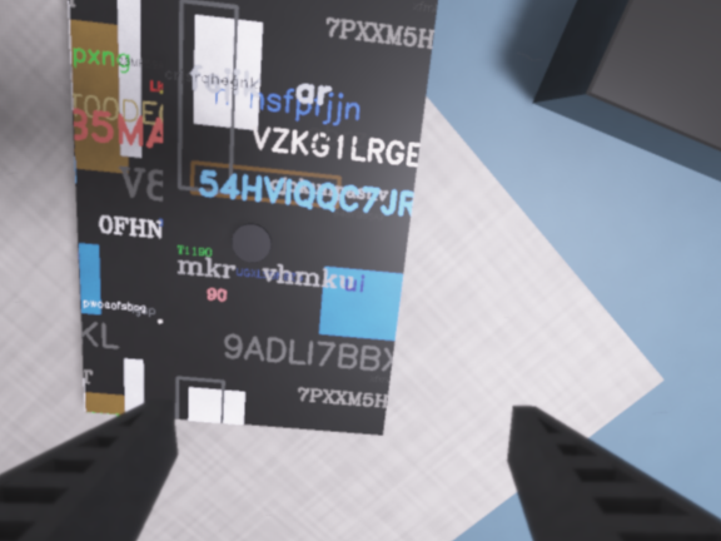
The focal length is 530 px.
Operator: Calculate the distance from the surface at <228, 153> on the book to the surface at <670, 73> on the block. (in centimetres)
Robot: 18.5 centimeters
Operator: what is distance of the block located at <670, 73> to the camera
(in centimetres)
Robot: 19.5 centimeters
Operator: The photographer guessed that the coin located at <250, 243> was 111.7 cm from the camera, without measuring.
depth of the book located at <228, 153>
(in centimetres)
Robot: 25.2 centimeters
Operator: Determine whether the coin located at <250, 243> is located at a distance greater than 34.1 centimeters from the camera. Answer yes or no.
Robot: no
